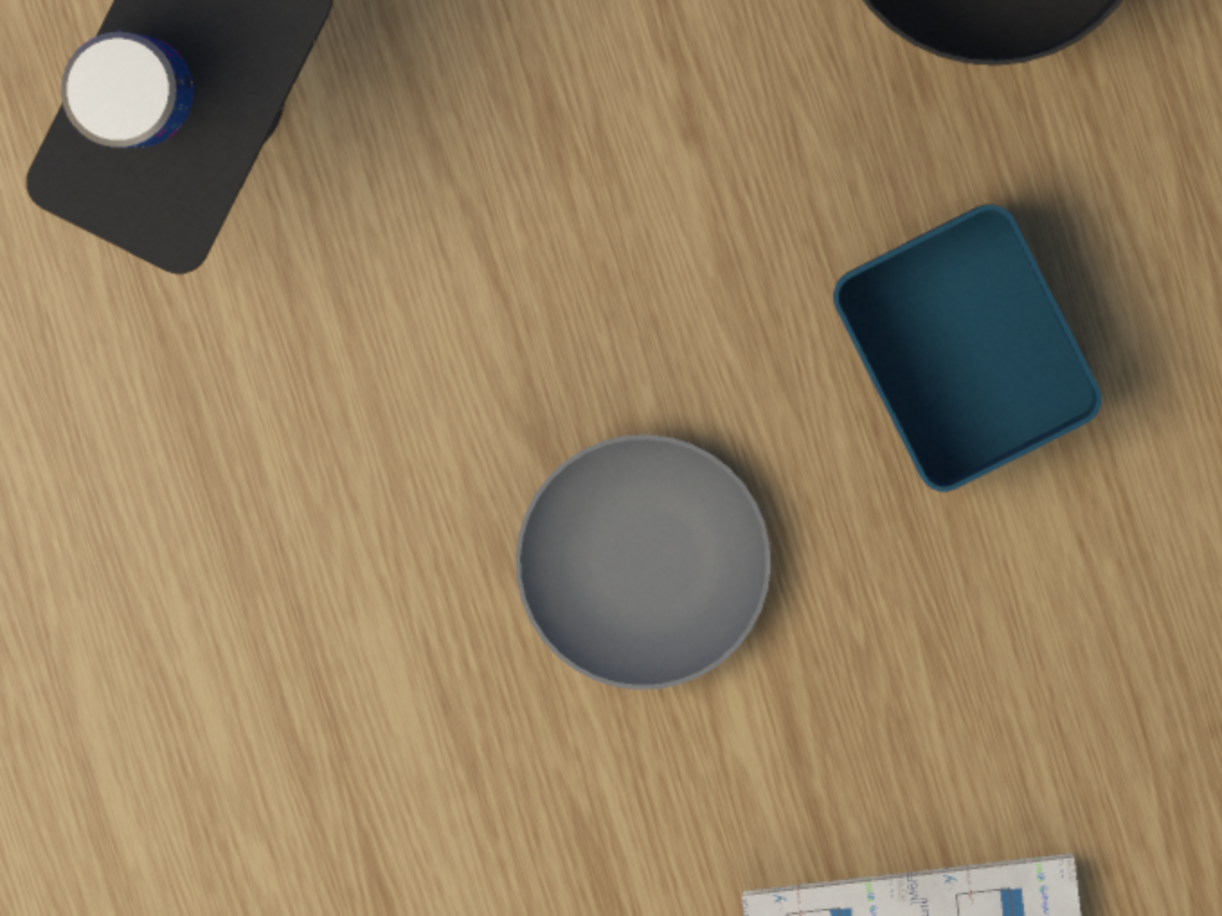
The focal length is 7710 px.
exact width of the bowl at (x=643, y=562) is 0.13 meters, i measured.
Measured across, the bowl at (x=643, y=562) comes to 0.13 meters.
